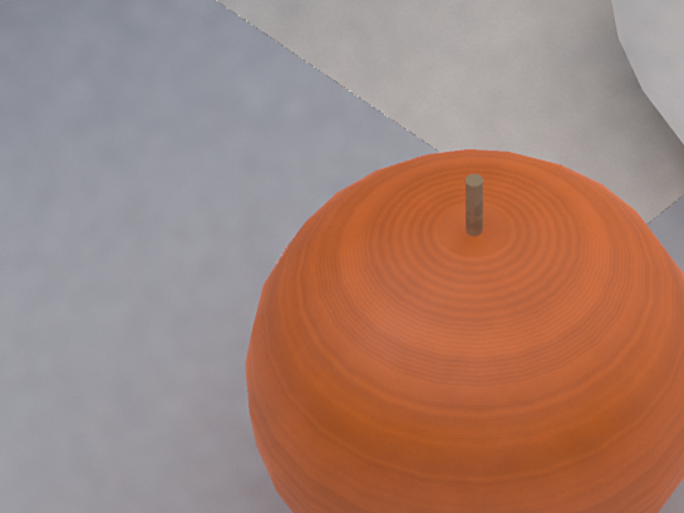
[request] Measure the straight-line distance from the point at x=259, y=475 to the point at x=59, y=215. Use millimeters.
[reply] 83
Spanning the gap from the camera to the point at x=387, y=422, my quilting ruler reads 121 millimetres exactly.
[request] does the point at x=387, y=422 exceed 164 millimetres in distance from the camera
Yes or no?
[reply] no
